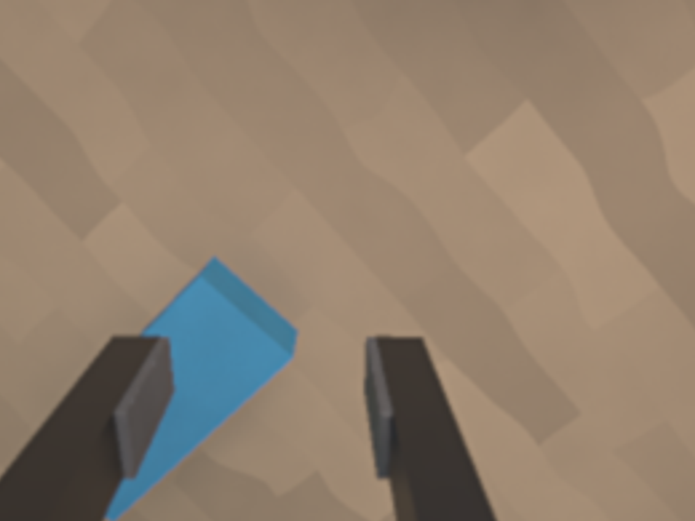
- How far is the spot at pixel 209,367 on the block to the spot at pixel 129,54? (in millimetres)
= 91
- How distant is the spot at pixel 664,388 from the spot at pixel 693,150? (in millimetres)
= 77
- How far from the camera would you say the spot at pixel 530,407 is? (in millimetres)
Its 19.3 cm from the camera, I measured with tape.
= 193
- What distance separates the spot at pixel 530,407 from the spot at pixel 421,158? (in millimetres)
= 96
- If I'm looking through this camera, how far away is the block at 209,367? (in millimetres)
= 164
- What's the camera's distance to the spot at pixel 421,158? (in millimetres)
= 166
